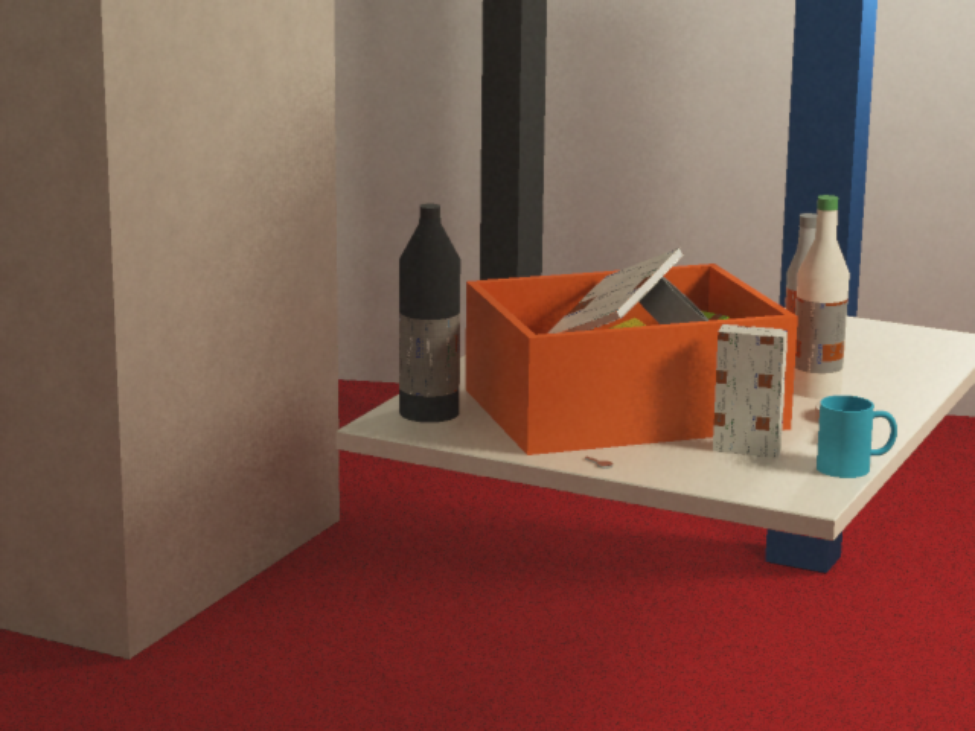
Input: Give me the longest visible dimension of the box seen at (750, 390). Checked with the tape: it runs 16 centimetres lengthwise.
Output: 16 centimetres end to end.
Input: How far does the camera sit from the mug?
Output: It's 256 centimetres away.
